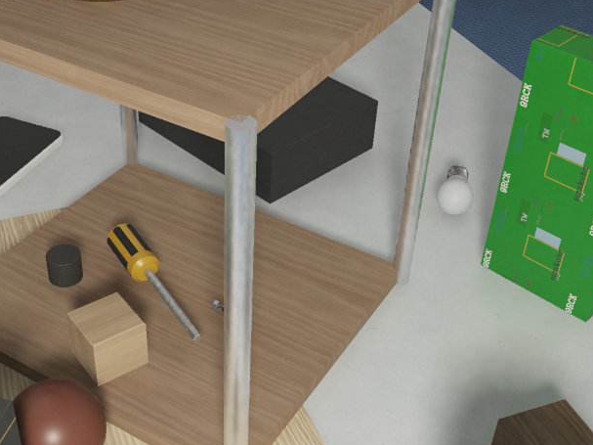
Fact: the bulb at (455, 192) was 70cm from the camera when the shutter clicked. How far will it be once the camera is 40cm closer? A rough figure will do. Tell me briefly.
That comes to 30cm.
